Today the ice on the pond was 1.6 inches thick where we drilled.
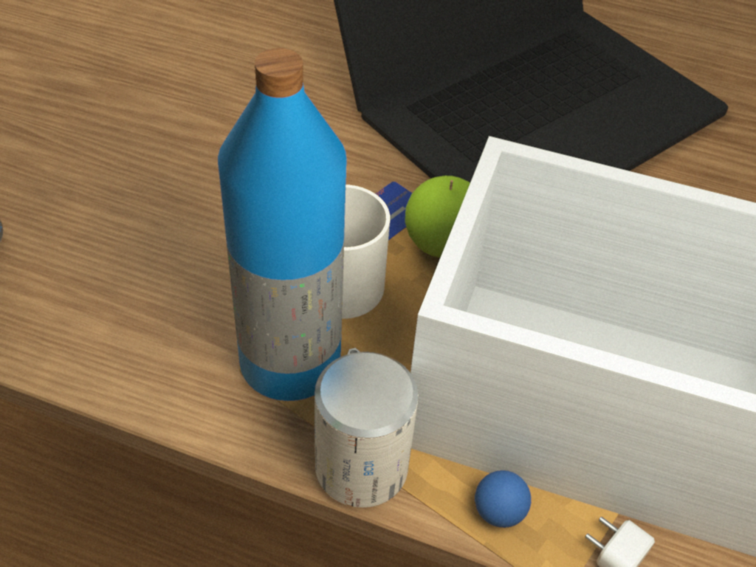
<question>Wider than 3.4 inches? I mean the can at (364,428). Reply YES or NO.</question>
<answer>NO.</answer>
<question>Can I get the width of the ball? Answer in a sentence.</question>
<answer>The width across the ball works out to 1.6 inches.</answer>
